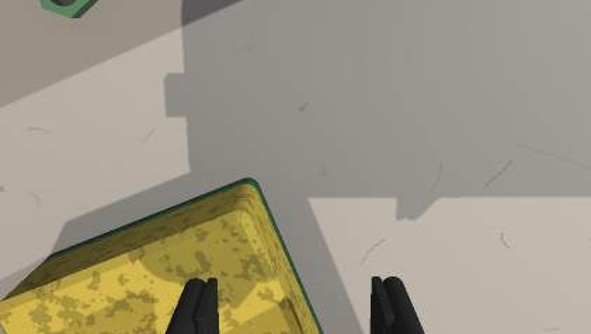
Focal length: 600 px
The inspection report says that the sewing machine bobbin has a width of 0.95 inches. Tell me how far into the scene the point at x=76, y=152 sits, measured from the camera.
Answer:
~6.7 inches
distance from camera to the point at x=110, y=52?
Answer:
~6.5 inches
